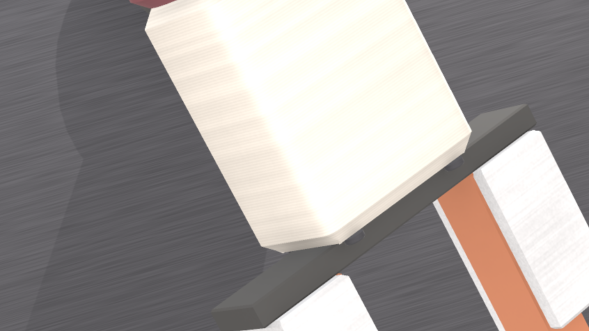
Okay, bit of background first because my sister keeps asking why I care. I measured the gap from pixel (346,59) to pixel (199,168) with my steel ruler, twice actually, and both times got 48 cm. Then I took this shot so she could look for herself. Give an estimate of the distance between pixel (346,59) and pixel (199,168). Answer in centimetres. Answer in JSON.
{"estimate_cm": 48}
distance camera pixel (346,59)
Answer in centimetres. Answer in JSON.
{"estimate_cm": 45.8}
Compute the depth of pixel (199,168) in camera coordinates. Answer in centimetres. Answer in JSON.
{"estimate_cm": 93.4}
